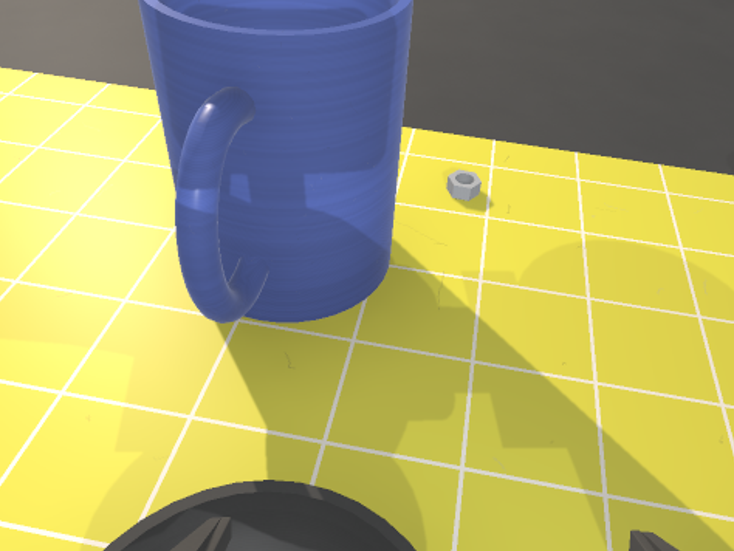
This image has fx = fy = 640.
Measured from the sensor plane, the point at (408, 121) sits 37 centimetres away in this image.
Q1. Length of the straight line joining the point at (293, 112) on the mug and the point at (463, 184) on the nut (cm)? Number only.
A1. 13.9

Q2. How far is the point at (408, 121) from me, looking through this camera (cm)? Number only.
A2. 37

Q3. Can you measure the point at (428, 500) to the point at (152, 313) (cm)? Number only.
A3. 12.7

